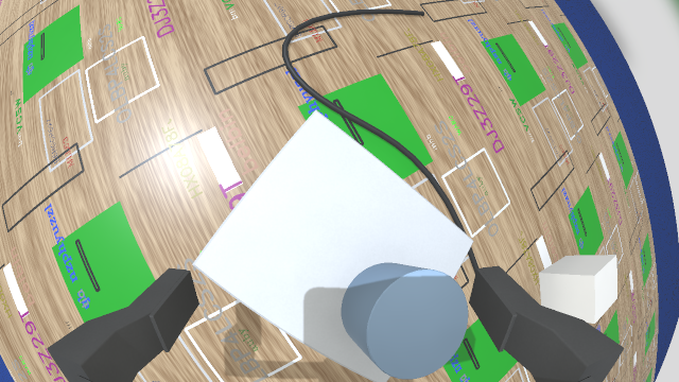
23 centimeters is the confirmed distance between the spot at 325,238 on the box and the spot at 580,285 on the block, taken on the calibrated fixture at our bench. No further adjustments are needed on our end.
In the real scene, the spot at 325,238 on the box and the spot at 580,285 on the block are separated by 23 centimeters, point to point.
